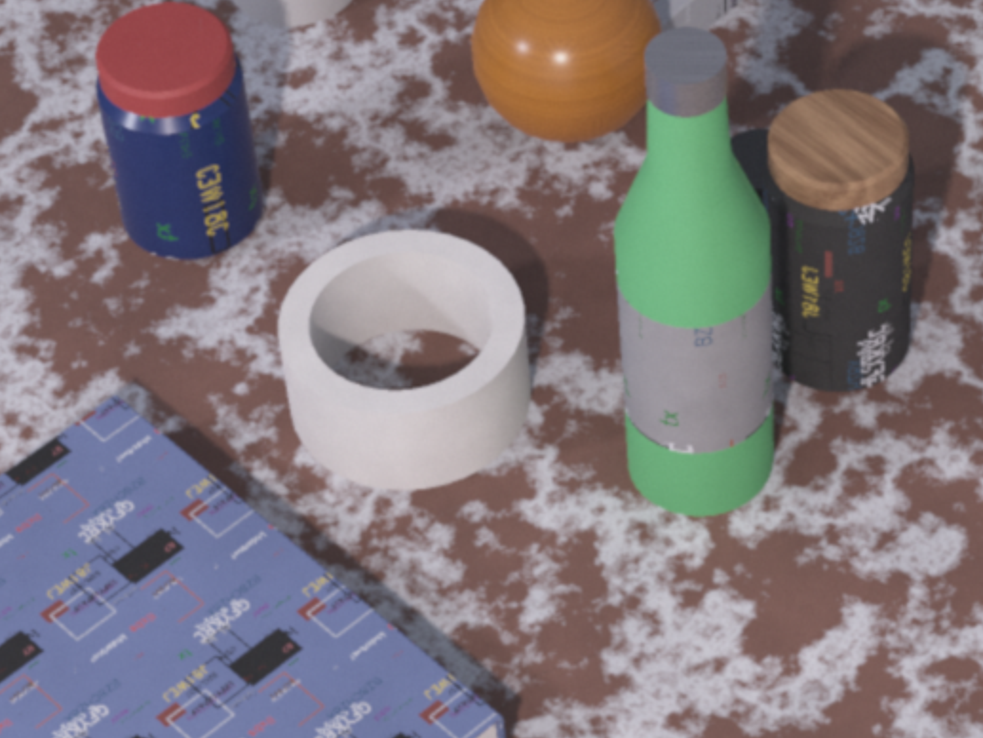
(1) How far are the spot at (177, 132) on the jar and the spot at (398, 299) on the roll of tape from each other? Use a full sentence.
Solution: The segment joining the spot at (177, 132) on the jar and the spot at (398, 299) on the roll of tape has a length of 0.12 meters.
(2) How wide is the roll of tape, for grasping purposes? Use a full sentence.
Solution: The physical width of the roll of tape comes out to 0.1 meters.
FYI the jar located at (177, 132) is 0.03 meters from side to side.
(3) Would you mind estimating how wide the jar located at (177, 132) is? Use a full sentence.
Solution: The jar located at (177, 132) measures 0.03 meters across.
